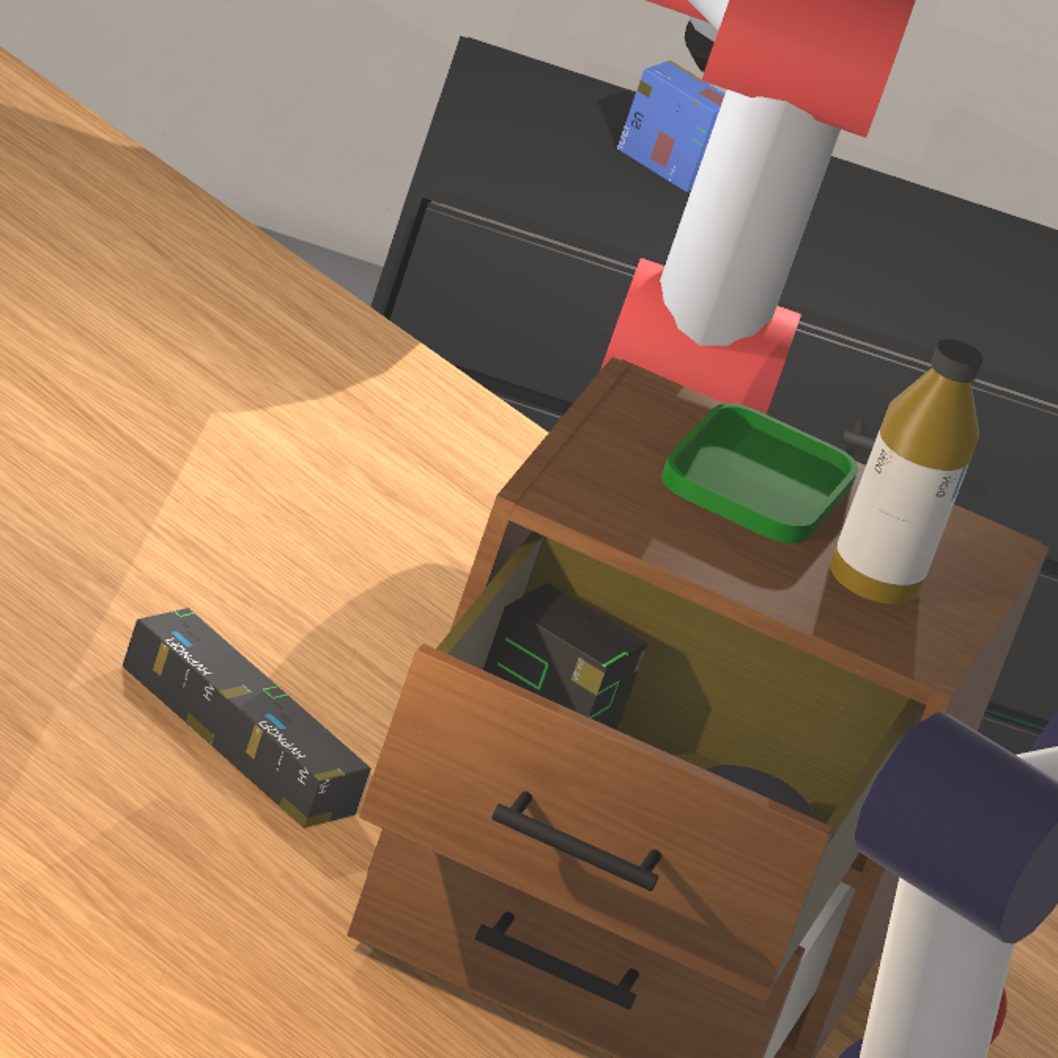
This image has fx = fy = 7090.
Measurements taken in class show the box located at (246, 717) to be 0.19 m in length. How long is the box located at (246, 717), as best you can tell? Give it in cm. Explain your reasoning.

Physical size ≈ 19.0 cm (given)
Answer: 19.0 cm
